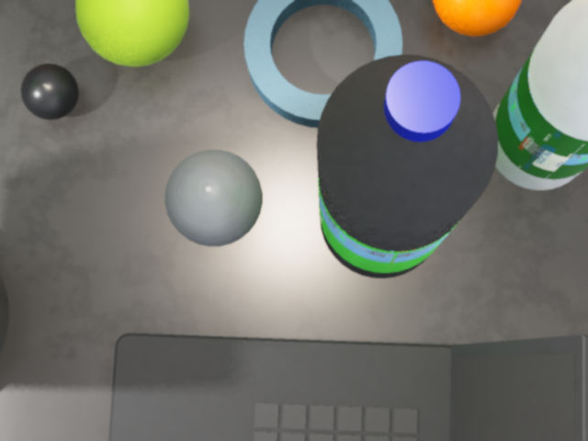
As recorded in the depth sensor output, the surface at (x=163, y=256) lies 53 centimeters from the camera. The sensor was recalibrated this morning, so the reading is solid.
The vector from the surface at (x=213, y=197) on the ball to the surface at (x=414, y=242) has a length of 13 centimeters.
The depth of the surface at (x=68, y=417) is 52 centimeters.
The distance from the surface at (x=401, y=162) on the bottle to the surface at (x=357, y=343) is 21 centimeters.
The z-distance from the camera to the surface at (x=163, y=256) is 53 centimeters.
